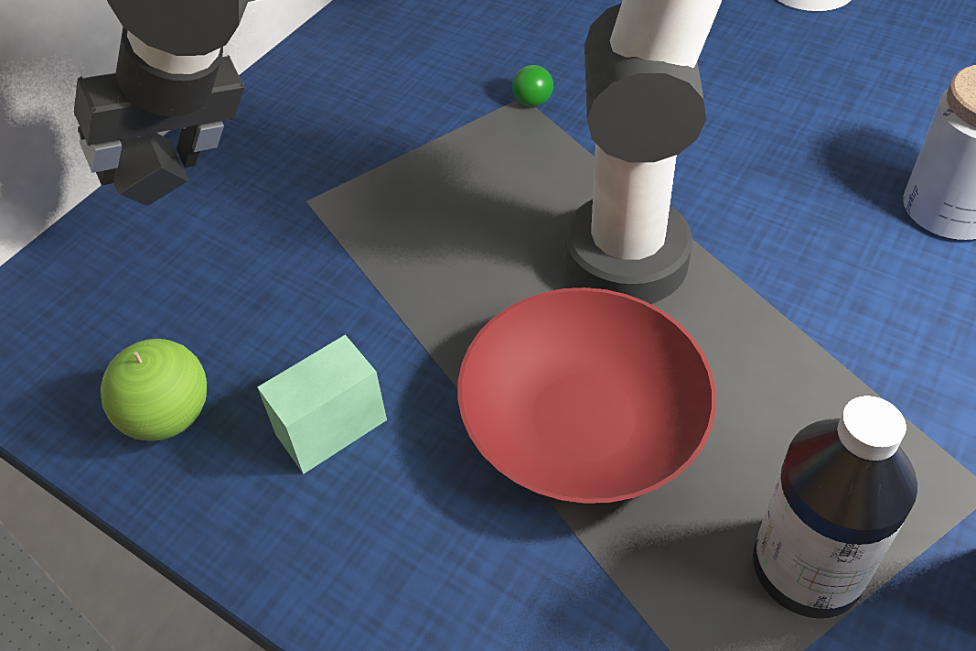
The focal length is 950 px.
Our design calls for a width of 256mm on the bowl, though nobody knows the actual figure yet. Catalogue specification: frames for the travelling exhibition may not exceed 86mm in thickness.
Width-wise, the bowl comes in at 175mm.
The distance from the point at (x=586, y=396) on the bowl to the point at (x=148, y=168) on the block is 369mm.
